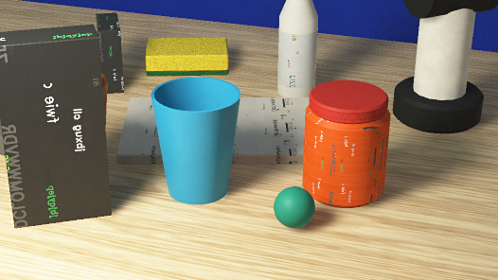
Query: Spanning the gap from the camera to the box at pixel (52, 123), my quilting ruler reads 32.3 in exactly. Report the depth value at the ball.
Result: around 33 in
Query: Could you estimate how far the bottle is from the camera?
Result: around 43.4 in
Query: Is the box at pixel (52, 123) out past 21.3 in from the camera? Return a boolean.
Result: true
